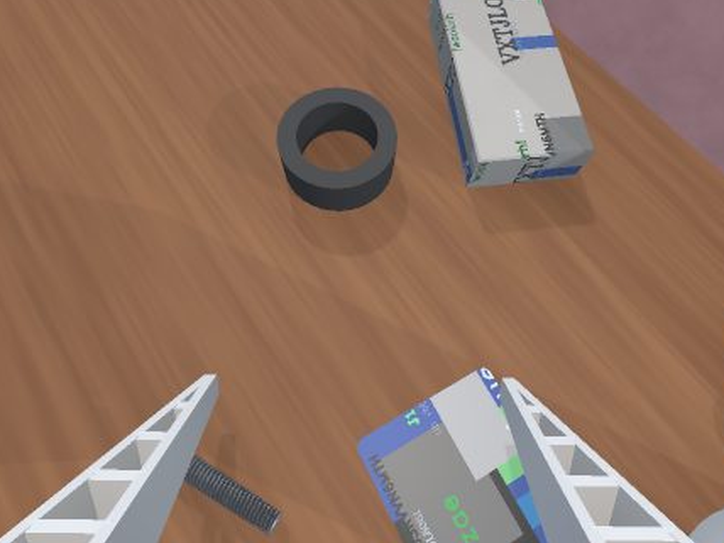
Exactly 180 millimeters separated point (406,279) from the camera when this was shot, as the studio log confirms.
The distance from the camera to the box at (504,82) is 185 millimeters.
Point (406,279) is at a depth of 180 millimeters.
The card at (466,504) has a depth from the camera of 154 millimeters.
